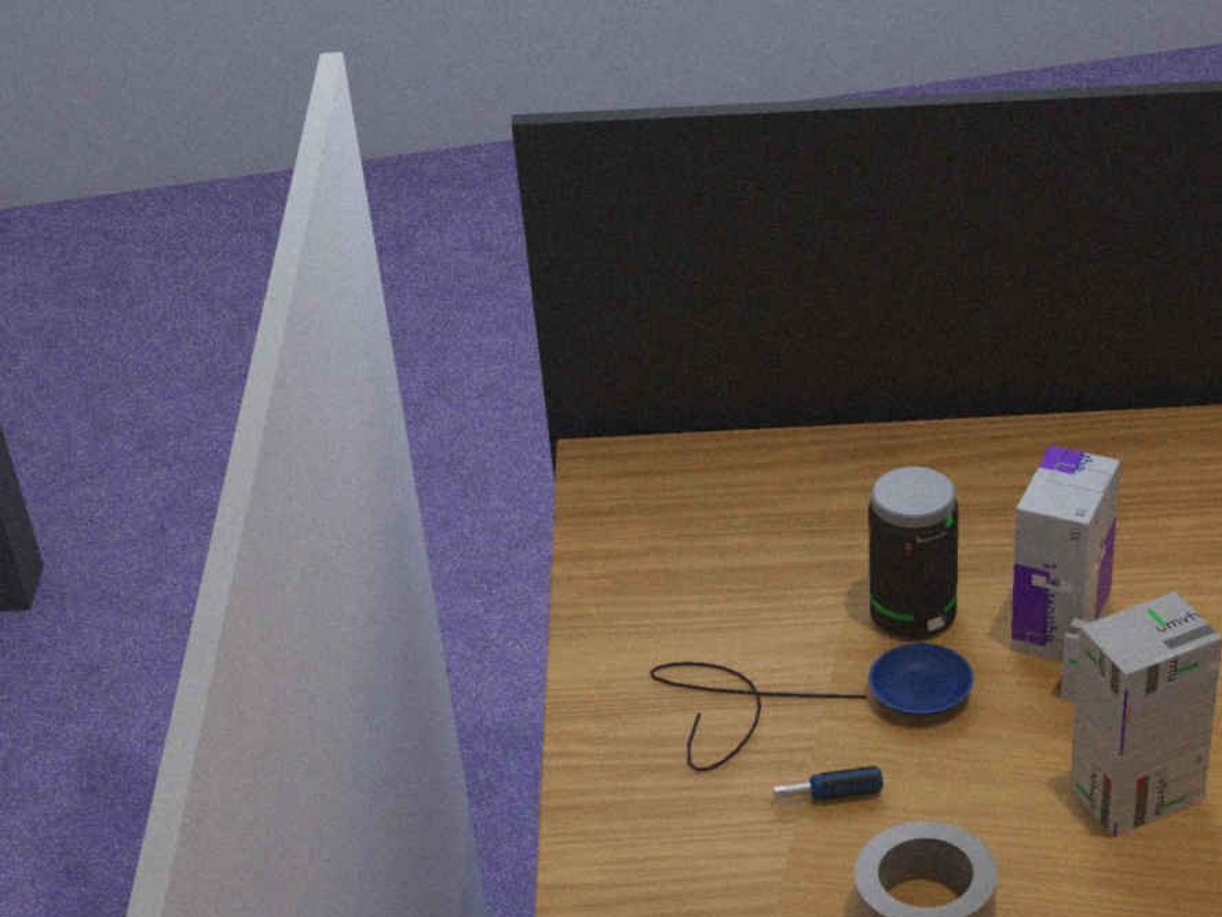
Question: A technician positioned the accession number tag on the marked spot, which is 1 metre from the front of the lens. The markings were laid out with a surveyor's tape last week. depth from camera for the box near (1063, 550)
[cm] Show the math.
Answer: Physical size ~ 18.9 cm
Edge pixels: (1055, 659), (1070, 451)
Apparent size = sqrt((1070 - 1055)**2 + (659 - 451)**2) = 209 px
Focal length ~ 2370 px
Distance from the camera = focal length * physical size / apparent size = 2370 * 18.9 / 209 = 214.3 cm
